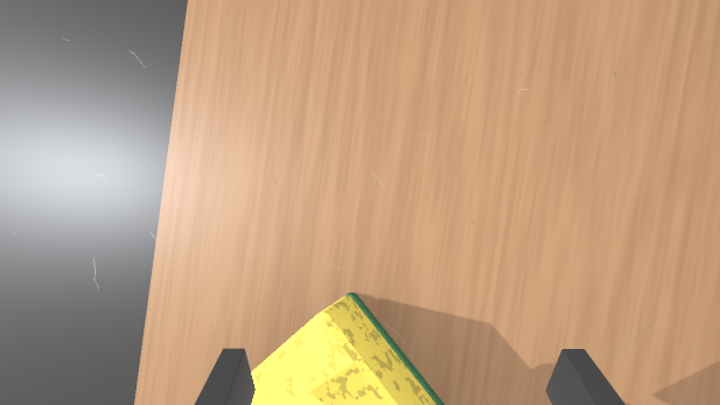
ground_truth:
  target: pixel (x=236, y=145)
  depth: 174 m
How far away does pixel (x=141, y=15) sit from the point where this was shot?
194 millimeters
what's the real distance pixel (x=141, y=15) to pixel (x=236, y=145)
96 millimeters
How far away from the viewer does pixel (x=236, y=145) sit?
Roughly 174 millimeters. The 174 m figure must have the wrong number or unit.
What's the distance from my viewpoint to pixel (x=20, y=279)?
216 millimeters
